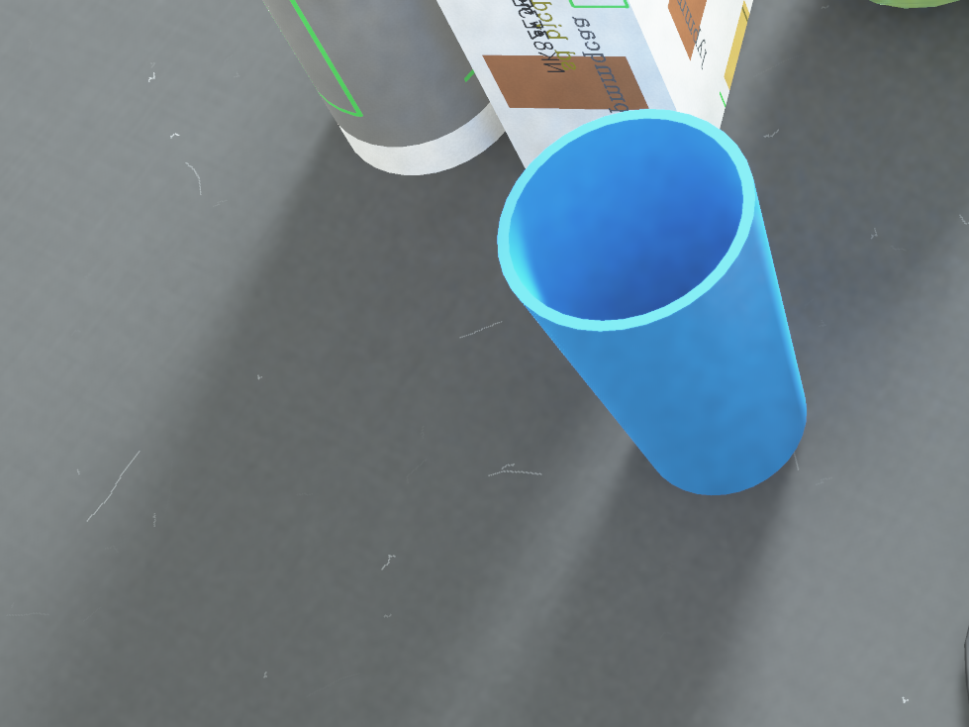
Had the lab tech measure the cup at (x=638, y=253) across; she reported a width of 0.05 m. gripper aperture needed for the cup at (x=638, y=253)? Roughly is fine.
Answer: 0.05 m.
